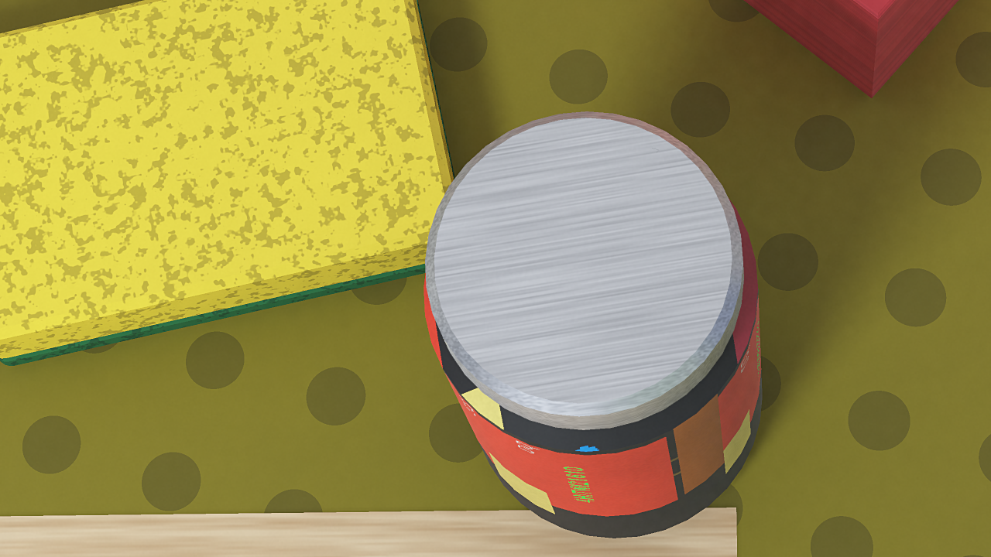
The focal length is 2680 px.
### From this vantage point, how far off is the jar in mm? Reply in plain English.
501 millimetres.

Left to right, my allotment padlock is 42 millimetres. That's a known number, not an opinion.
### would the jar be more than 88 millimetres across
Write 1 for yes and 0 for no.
0

